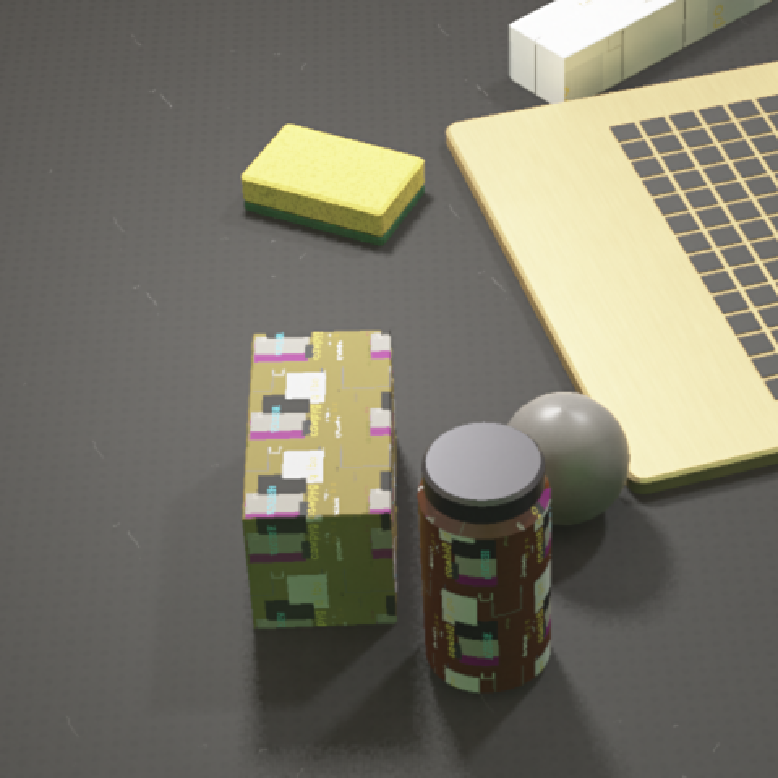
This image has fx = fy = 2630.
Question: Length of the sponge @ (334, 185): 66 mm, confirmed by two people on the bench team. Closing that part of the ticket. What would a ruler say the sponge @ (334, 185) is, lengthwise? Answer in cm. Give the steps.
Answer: True size = 6.6 cm (from the question)
Answer: 6.6 cm
